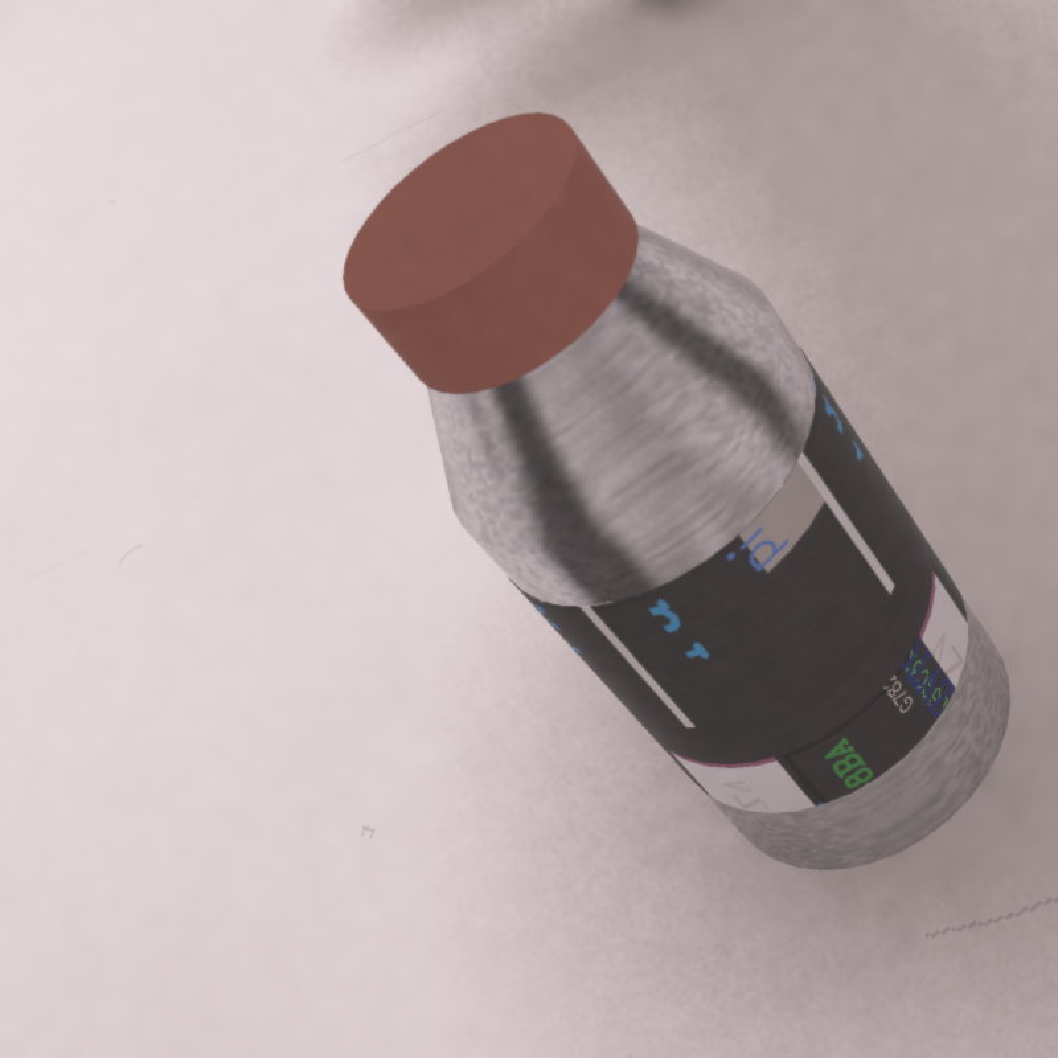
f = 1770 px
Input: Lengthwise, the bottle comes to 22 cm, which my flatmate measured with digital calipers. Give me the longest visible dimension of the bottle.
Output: It's 22 cm long.
